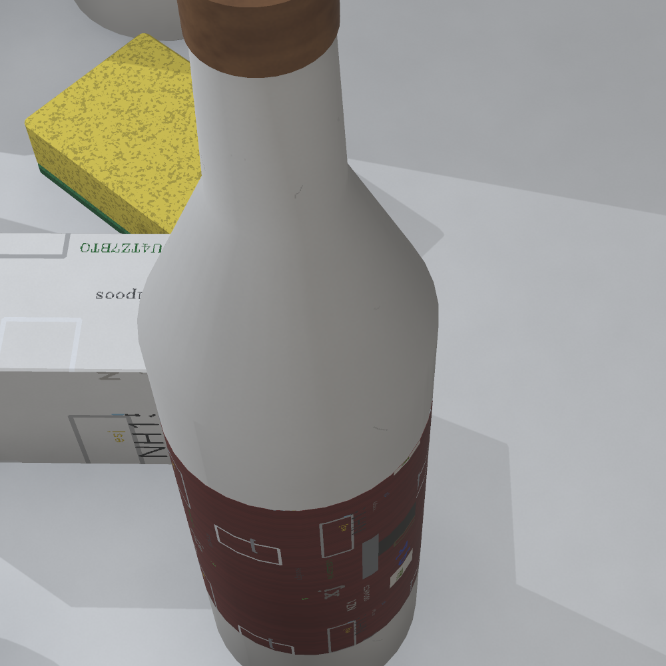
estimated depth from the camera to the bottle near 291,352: 29 centimetres
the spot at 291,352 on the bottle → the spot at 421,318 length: 4 centimetres
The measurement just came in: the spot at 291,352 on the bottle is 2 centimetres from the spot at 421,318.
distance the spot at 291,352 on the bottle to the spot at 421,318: 2 centimetres
